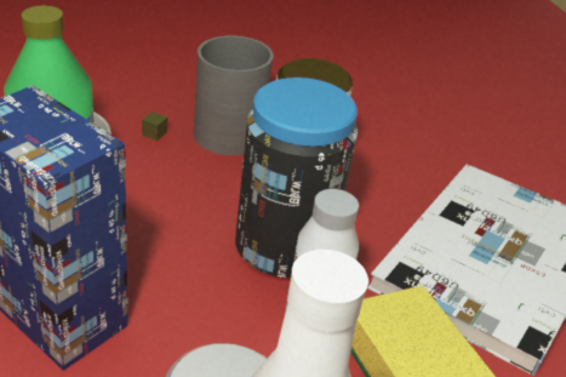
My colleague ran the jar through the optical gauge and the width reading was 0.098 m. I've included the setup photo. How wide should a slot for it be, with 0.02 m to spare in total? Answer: 0.118 m
